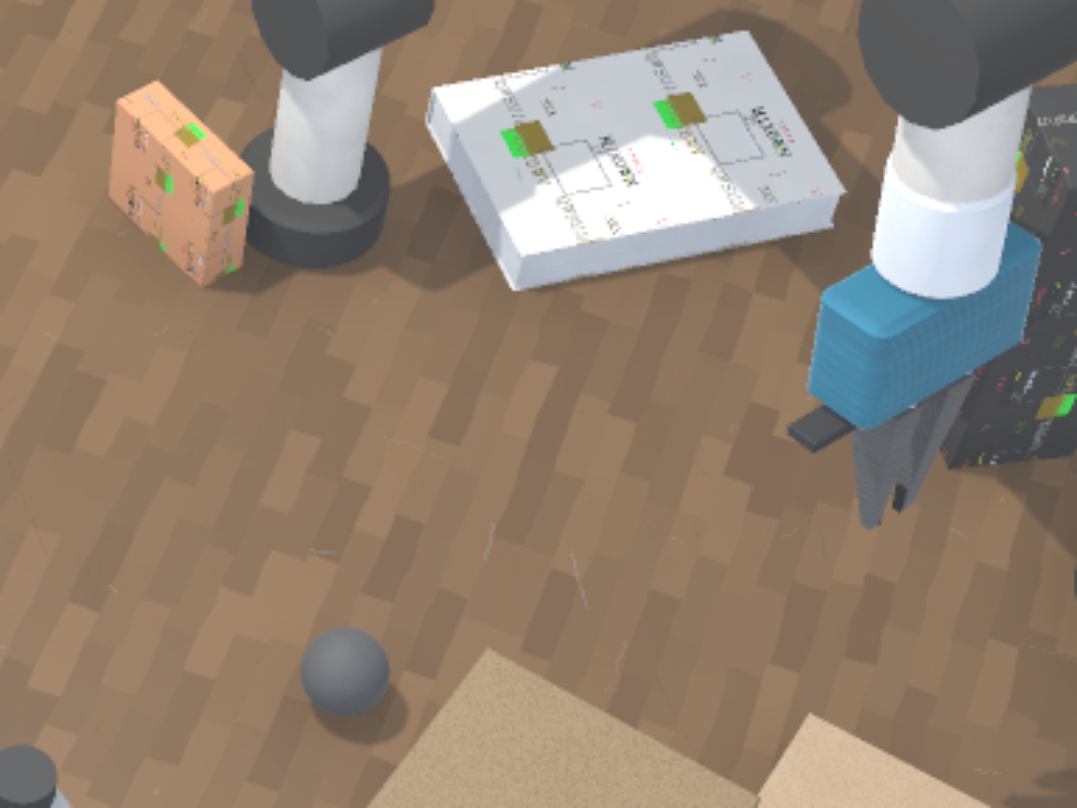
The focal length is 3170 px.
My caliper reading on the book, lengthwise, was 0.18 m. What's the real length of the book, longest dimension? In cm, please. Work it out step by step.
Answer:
Real size = 18.0 cm (your figure)
There's nothing to calculate: the length is 18.0 cm.
